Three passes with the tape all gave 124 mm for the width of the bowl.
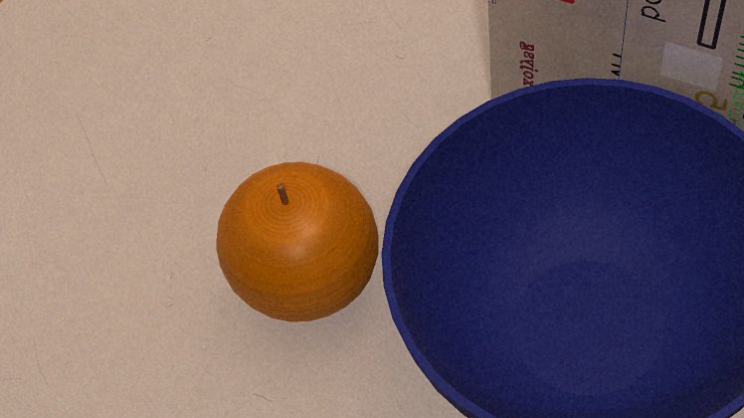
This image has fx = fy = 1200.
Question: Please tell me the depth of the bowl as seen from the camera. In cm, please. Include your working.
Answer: True size = 12.4 cm (given)
Opposite edges: (452, 123), (739, 410)
Size in the image = √((739 - 452)² + (410 - 123)²) = 406 px
Depth = focal length · true size / size in the image = 1200 · 12.4 / 406 = 36.7 cm
